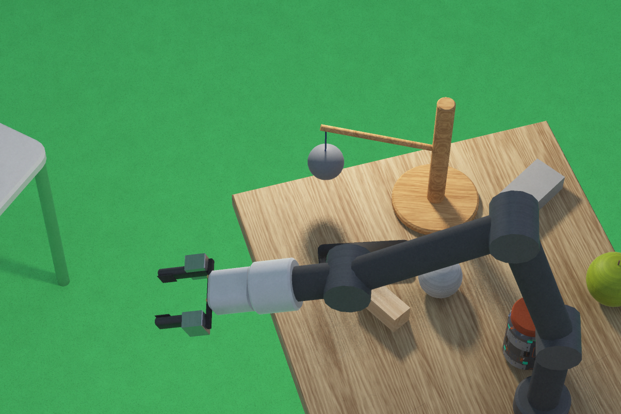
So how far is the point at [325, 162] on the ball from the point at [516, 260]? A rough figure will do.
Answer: Roughly 0.5m.
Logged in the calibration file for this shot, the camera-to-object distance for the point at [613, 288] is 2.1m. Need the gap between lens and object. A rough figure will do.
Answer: 2.1m.
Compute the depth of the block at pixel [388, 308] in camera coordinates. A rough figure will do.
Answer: Roughly 2.1m.
